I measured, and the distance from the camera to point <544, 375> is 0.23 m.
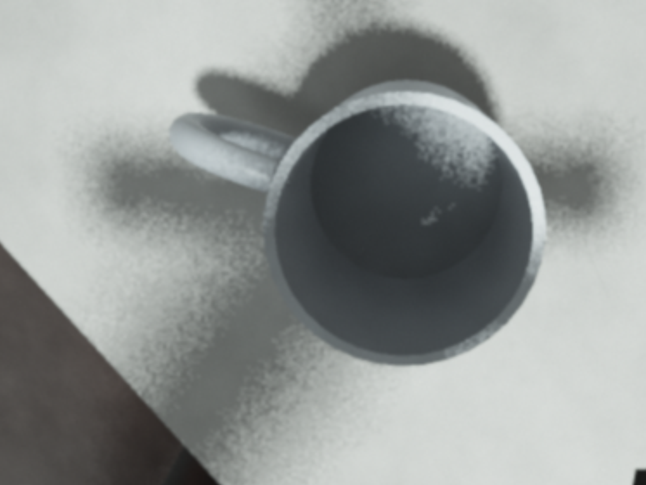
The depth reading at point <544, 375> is 0.23 m.
